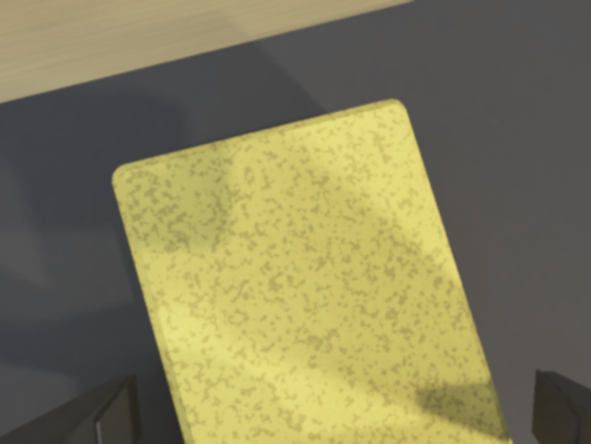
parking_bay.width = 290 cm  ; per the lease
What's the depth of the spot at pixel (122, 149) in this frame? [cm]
roughly 13.9 cm
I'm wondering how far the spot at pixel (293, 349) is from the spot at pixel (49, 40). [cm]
roughly 11.1 cm
